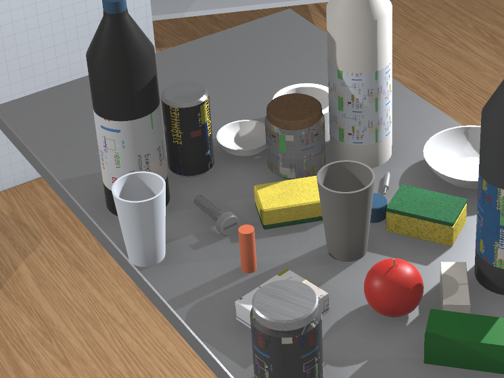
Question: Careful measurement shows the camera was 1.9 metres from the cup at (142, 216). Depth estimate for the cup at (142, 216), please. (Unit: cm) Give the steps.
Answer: Distance ≈ 190.0 cm (given)
No estimate is needed, so the answer is 190.0 cm.
